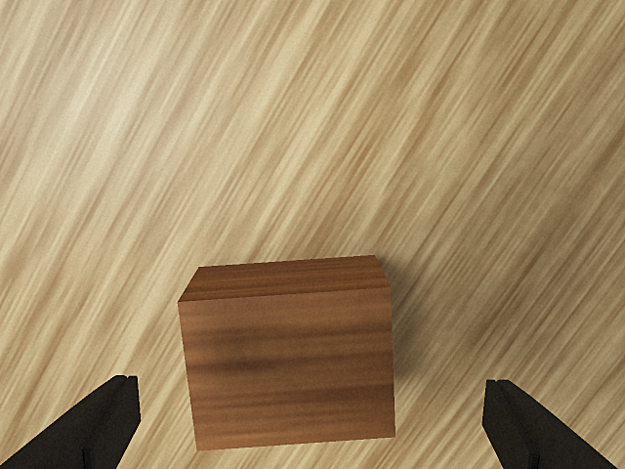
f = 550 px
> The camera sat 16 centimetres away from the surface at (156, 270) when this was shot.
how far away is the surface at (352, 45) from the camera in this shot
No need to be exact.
roughly 15 centimetres
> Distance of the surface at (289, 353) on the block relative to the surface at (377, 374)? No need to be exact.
roughly 2 centimetres
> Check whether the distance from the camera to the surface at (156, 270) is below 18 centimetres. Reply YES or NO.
YES
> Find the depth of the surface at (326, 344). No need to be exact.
roughly 14 centimetres
